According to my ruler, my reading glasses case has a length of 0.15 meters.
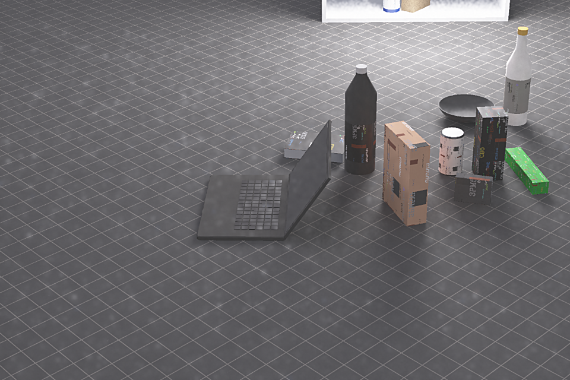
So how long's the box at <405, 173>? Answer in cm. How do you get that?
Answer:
Depth ~ 265.0 cm
Edge pixels: (404, 223), (407, 124)
Size in pixels = sqrt((407 - 404)**2 + (223 - 124)**2) = 99 px
Focal length ~ 1030 px
Actual size = depth * size in pixels / focal length = 265.0 * 99 / 1030 = 25.5 cm
